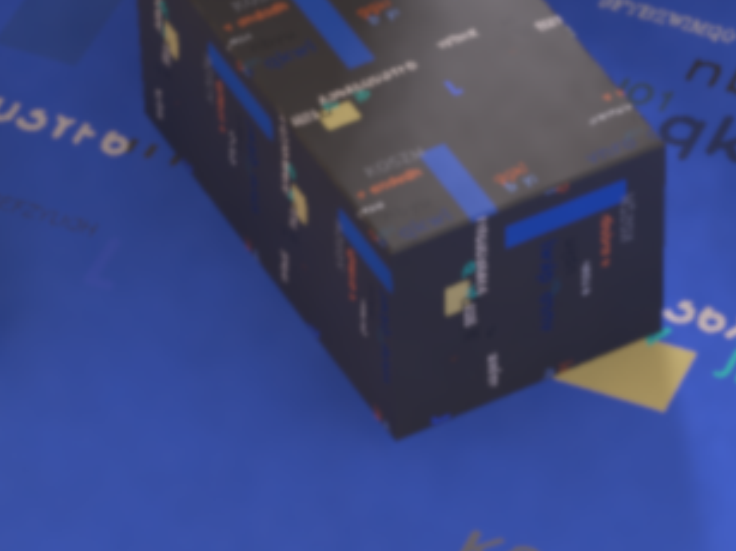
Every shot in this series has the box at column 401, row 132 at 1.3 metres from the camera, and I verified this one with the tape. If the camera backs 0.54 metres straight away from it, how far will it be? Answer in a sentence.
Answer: Going by the figure you gave, it's 1.84 metres.
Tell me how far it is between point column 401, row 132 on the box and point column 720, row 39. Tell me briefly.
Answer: Straight line: 0.14 metres.
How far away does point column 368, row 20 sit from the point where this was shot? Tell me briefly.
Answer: Depth: 1.33 metres.
